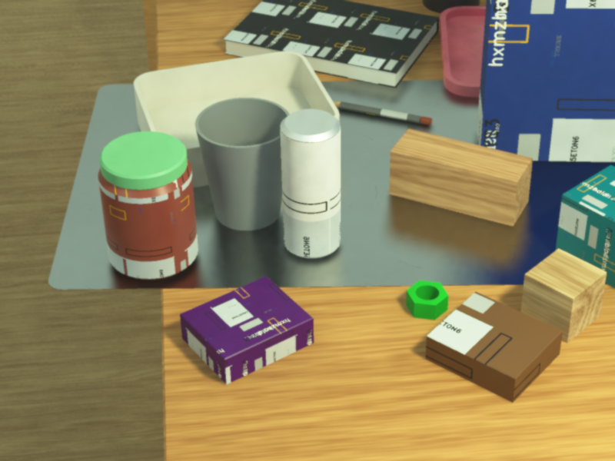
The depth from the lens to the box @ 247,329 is 107.7cm.
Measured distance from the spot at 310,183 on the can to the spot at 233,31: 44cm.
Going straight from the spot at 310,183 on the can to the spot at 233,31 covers 44cm.
